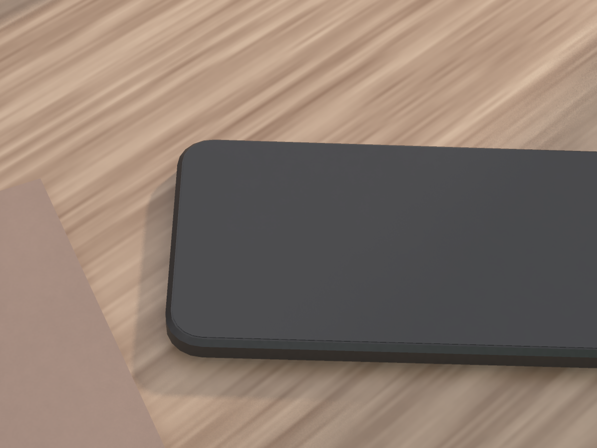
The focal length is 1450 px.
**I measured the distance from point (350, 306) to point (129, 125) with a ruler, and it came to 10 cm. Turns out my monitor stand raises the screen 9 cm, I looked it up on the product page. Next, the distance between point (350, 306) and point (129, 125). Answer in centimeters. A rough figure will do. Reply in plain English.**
You said it's 10 cm.

